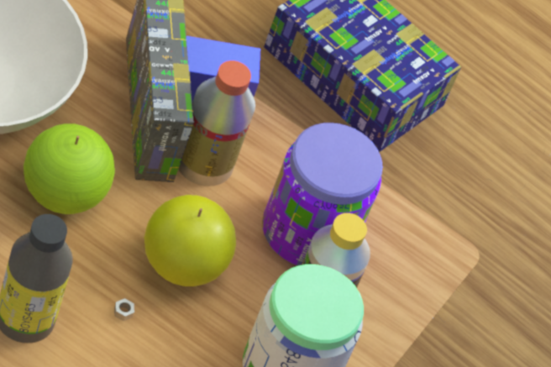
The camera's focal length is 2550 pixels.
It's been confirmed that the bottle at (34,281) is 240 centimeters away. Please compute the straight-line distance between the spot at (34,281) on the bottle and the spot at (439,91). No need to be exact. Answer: 56 centimeters
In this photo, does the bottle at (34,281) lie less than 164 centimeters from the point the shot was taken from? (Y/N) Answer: N
